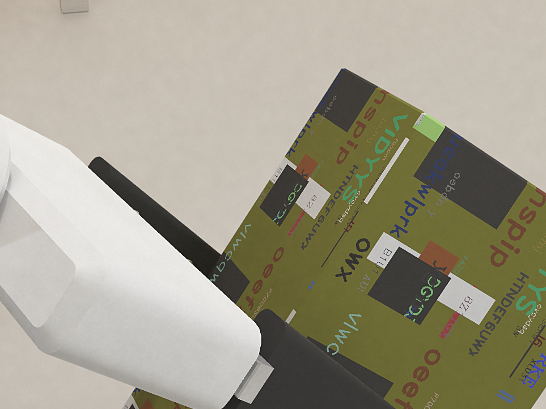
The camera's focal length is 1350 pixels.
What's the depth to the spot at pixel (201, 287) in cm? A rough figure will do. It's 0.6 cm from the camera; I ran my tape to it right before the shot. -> About 35 cm, going by the photo. Is 0.6 cm a typo?
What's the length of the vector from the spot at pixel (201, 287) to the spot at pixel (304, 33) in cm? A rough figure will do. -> 290 cm
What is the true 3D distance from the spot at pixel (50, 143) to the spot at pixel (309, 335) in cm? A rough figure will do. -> 10 cm
